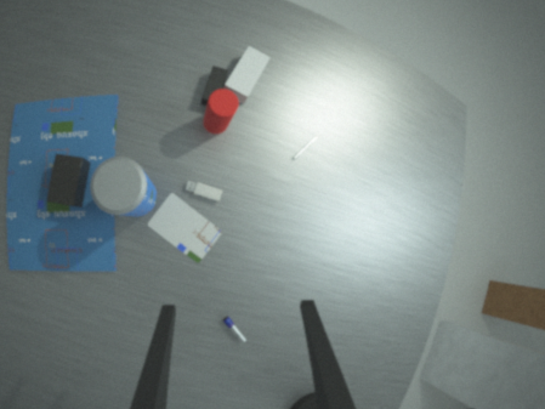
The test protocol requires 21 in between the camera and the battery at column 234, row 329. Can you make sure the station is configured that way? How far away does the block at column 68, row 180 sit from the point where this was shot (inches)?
11.8 in.
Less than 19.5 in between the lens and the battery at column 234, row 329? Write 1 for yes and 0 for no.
1
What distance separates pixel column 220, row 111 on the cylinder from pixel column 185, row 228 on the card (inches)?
6.3 in.
